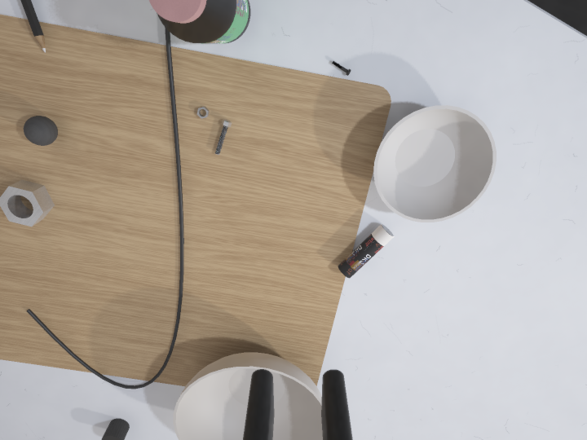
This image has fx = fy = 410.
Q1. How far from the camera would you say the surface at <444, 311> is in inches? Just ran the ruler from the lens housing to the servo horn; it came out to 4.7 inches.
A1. 18.3 inches

